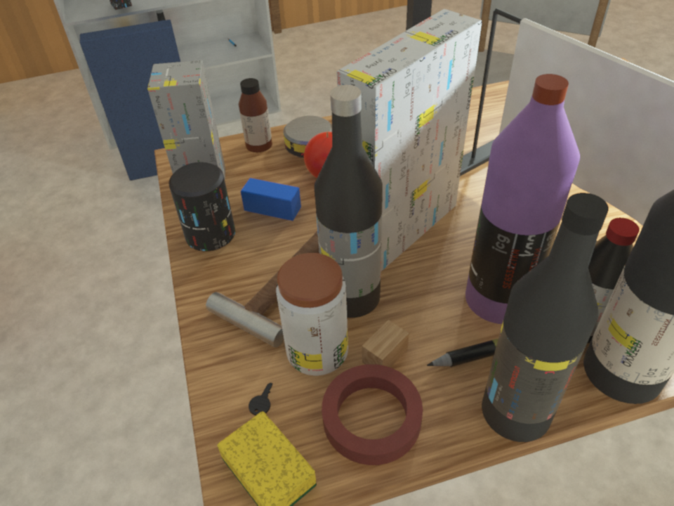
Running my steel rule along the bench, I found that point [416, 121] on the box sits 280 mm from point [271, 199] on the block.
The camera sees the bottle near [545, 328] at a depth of 514 mm.
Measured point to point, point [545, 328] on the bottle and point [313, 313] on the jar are 236 mm apart.
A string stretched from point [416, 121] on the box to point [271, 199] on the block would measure 280 mm.
